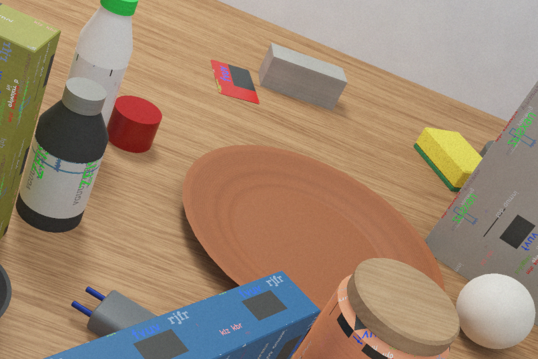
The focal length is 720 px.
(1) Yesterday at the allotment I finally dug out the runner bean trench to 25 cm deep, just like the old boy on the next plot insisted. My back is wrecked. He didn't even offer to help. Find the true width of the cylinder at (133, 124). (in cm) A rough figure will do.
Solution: 5 cm
